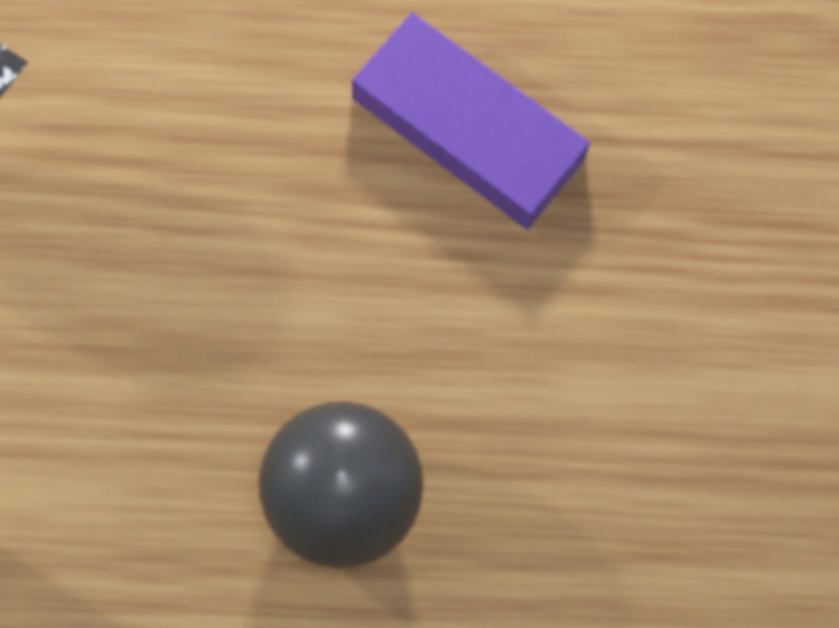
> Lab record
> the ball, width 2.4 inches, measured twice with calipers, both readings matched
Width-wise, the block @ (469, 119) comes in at 1.7 inches.
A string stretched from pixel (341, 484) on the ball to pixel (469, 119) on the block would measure 6.8 inches.
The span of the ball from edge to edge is 2.4 inches.
